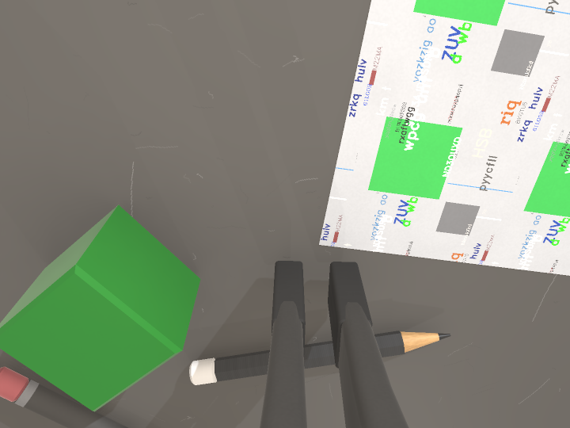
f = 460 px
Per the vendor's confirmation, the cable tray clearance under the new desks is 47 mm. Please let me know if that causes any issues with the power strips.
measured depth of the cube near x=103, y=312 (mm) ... 121
